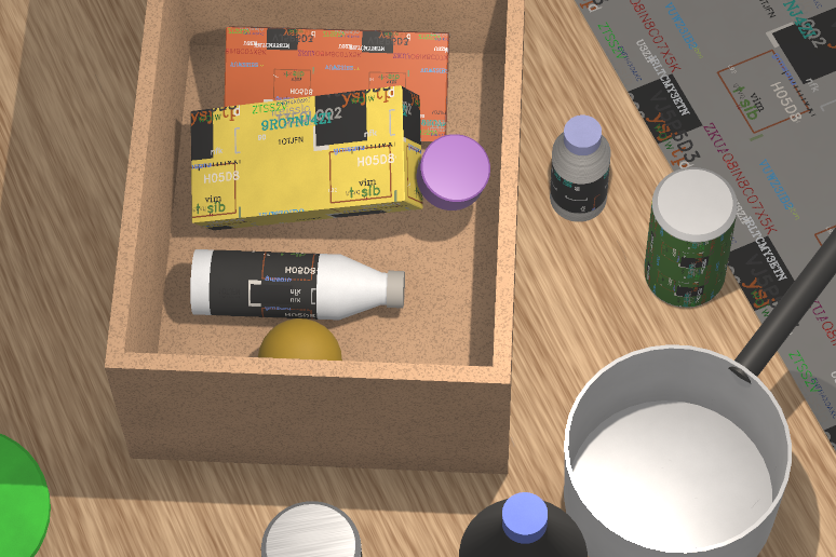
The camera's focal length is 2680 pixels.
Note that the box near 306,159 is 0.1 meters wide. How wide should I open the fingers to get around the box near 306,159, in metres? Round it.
0.1 meters
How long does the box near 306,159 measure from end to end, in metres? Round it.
0.2 meters
